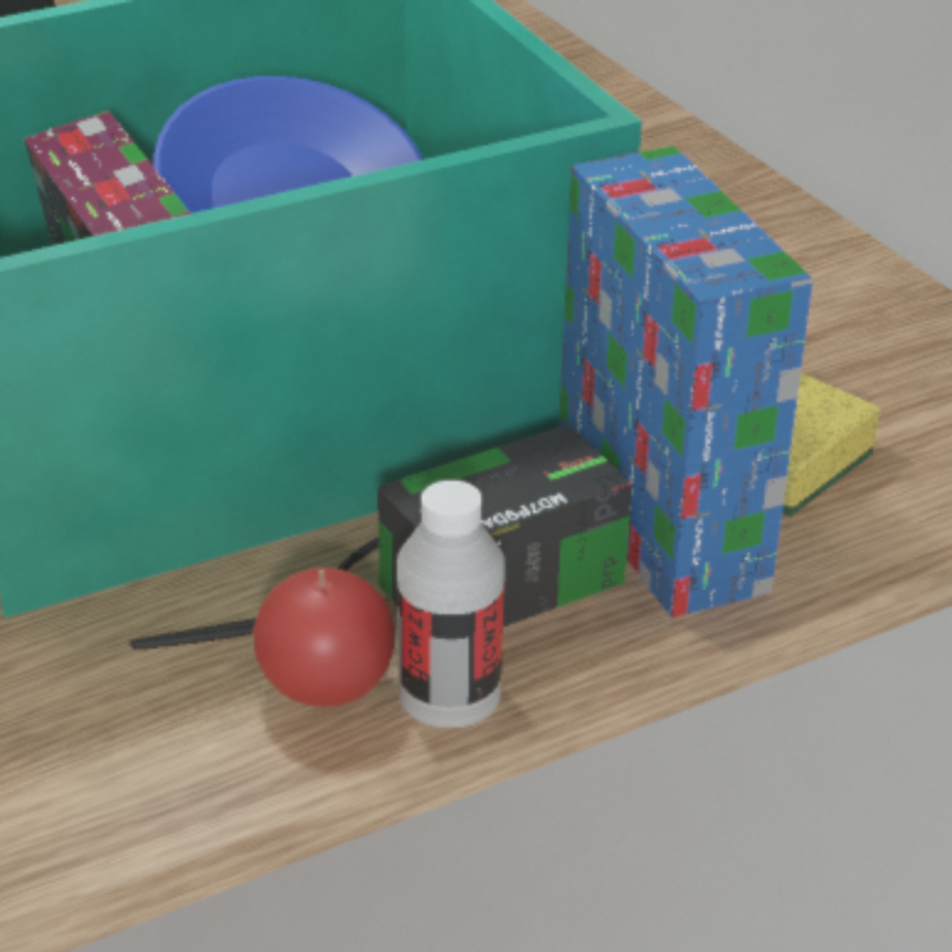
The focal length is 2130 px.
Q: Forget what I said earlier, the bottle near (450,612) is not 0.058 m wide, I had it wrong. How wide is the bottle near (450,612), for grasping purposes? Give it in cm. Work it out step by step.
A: Distance from the camera ≈ 109.3 cm
Opposite edges: (398, 604), (501, 604)
Size in pixels = 501 − 398 = 103 px
Actual size = distance from the camera × size in pixels / focal length = 109.3 × 103 / 2130 = 5.3 cm
